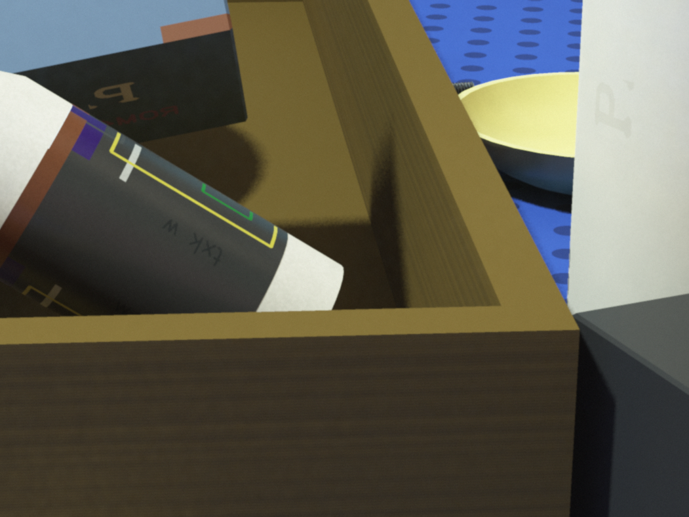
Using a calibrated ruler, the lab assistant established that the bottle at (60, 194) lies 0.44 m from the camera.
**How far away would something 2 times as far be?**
0.88 m

